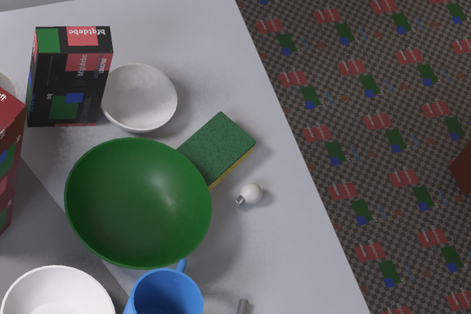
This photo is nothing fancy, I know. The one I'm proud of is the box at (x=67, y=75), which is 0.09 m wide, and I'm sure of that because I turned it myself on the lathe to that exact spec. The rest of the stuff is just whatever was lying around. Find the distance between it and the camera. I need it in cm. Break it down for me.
Actual size = 9.0 cm (as stated)
Edges: (29, 76), (107, 76)
Size in pixels = 107 − 29 = 78 px
Focal length ≈ 1130 px
Distance = focal length × actual size ÷ size in pixels = 1130 × 9.0 ÷ 78 = 130.4 cm
